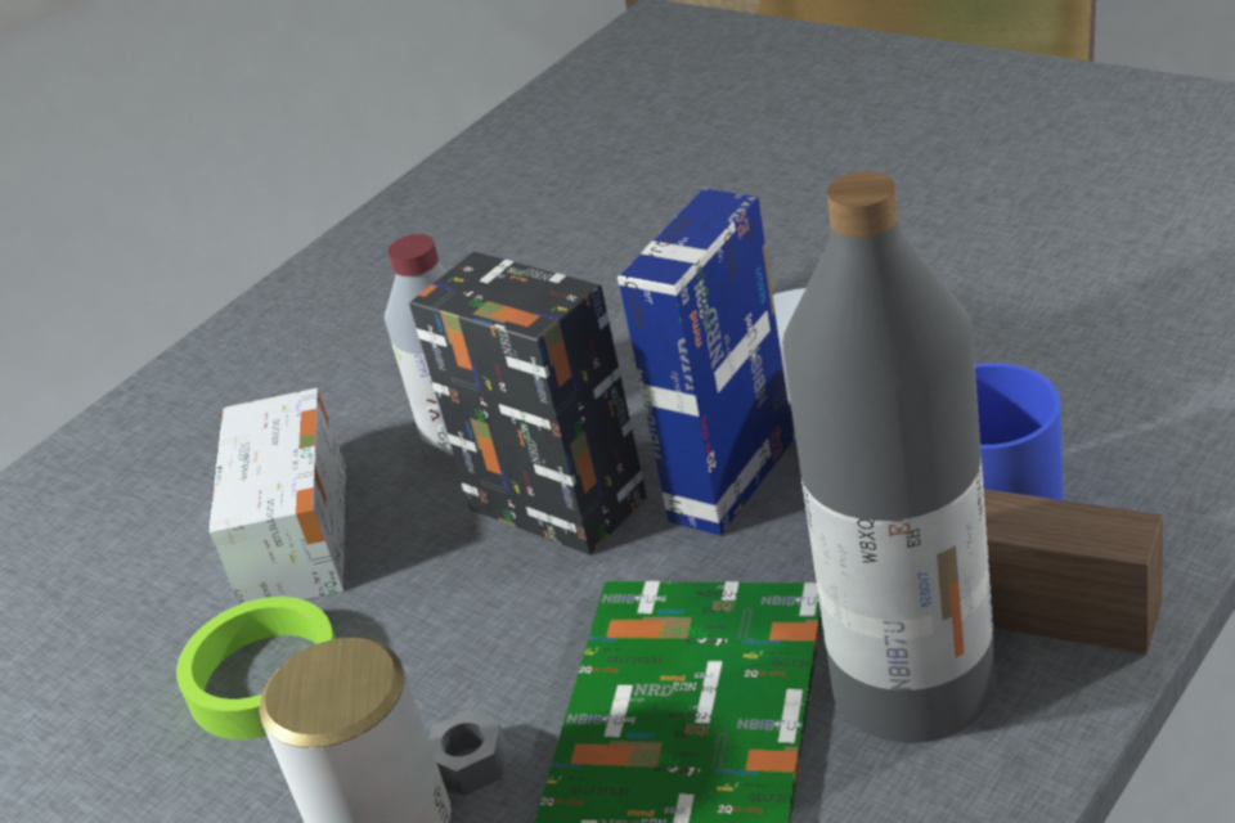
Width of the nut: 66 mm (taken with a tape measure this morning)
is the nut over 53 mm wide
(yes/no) yes
